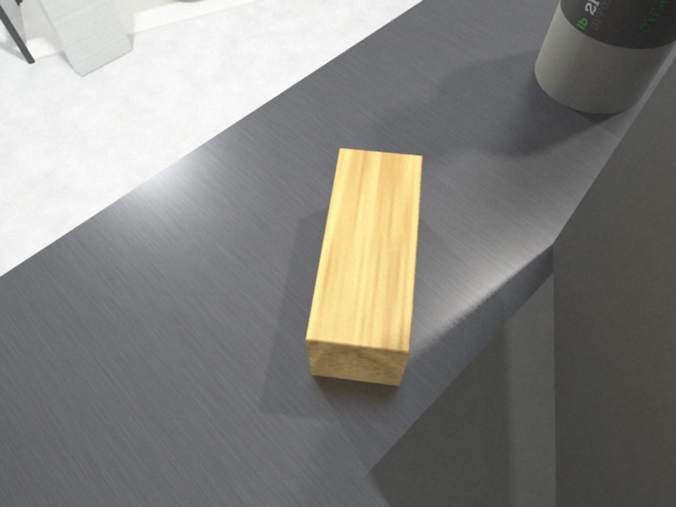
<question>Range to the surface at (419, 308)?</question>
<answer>Approximately 211 mm.</answer>
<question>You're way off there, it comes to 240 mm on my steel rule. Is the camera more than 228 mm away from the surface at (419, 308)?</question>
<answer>Yes.</answer>
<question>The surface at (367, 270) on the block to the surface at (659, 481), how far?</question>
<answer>Approximately 114 mm.</answer>
